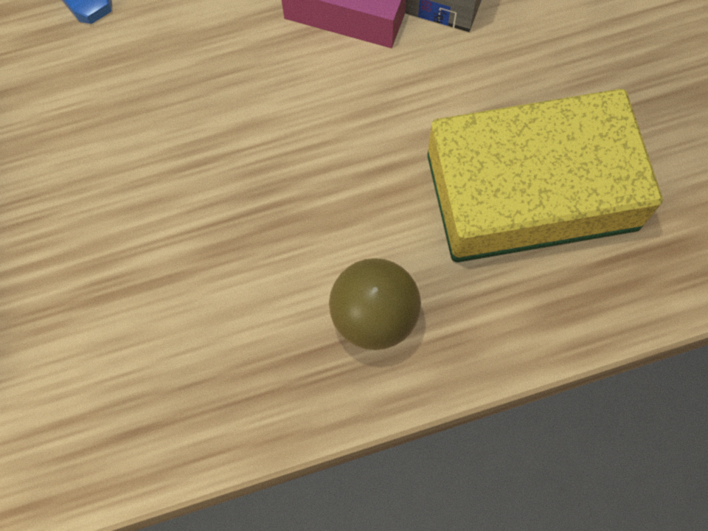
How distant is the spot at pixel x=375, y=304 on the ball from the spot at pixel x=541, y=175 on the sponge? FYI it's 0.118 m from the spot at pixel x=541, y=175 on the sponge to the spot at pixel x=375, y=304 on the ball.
0.118 m

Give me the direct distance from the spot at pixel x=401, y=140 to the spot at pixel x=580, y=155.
About 0.109 m

